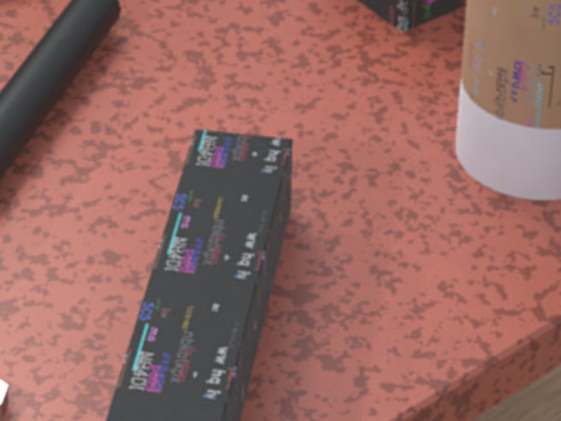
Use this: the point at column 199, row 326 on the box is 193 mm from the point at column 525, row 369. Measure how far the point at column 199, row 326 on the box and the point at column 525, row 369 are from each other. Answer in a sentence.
The Euclidean distance from the point at column 199, row 326 on the box to the point at column 525, row 369 measures 193 mm.
